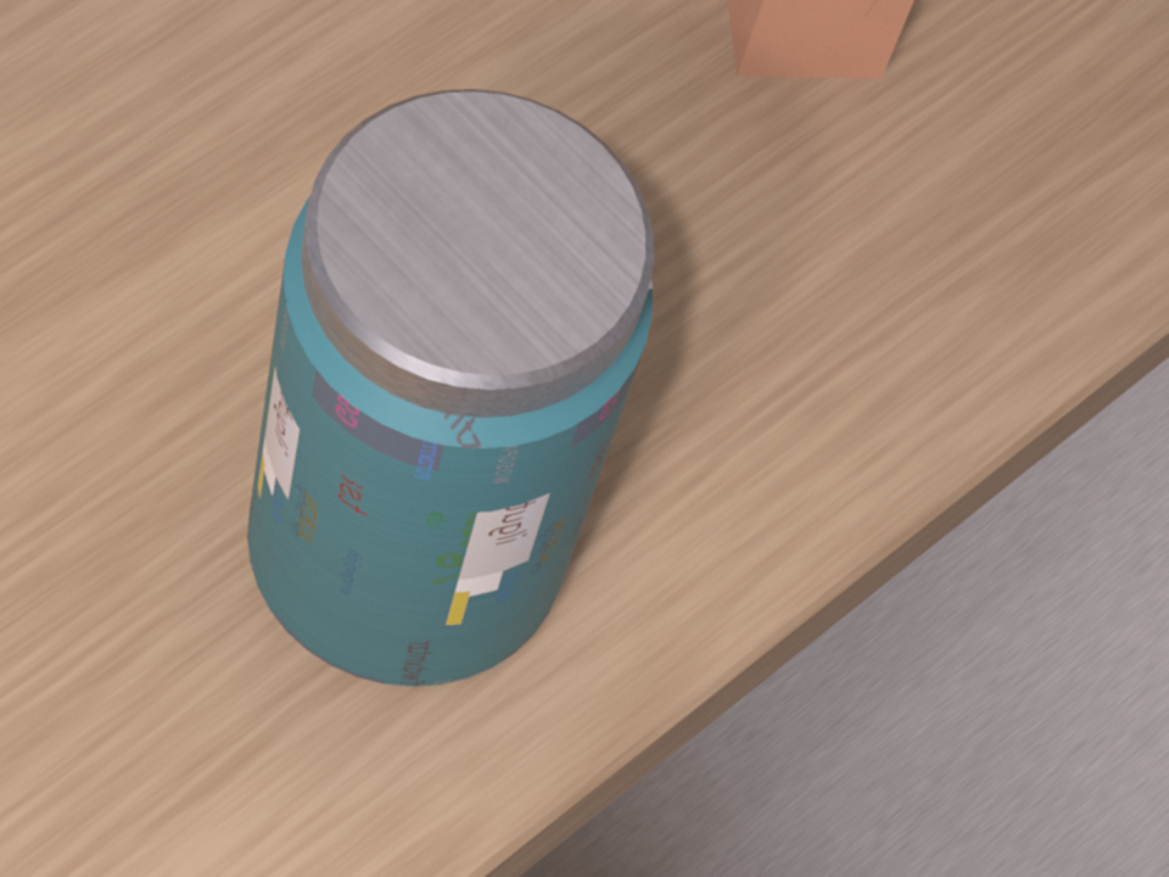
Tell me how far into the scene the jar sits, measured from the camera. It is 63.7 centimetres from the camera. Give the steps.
Depth ≈ 63.7 cm (your figure)
So the depth is 63.7 cm.
